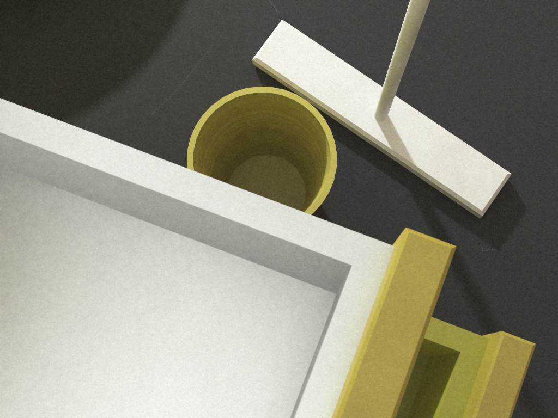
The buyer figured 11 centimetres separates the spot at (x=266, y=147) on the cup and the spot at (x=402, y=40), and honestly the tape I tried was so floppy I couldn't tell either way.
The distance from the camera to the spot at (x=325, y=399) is 23.3 centimetres.
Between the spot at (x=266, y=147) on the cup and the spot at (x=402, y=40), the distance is 14.5 centimetres.
